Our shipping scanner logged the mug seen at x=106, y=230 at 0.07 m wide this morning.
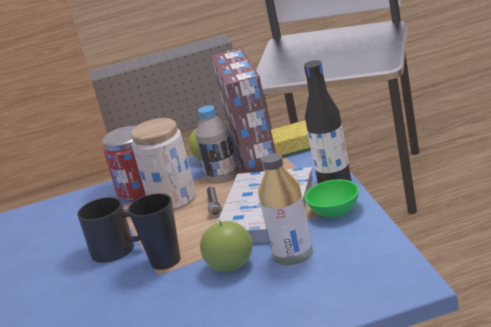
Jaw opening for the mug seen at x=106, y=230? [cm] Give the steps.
True span ≈ 7.0 cm (from the question)
Answer: 7.0 cm
